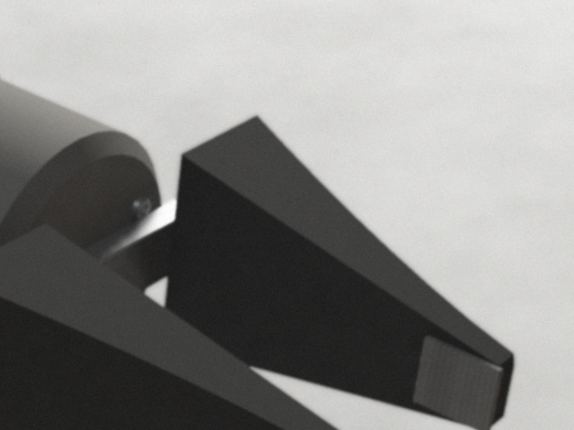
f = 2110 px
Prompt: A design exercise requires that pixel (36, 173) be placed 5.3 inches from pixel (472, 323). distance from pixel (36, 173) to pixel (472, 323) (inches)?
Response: 3.5 inches

